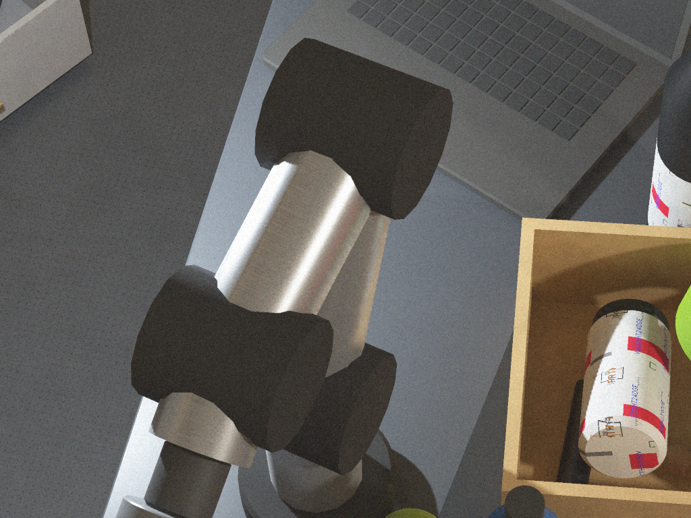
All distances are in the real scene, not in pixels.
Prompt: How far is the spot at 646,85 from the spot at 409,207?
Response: 1.8 feet

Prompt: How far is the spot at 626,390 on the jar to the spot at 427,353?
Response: 0.7 feet

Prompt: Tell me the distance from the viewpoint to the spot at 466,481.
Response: 6.1 feet

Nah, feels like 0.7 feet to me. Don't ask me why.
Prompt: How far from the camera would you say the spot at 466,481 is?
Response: 6.1 feet

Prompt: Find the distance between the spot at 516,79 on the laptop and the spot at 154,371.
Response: 2.2 feet

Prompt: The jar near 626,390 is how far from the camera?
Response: 5.8 feet

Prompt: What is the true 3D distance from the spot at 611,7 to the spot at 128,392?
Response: 3.2 feet

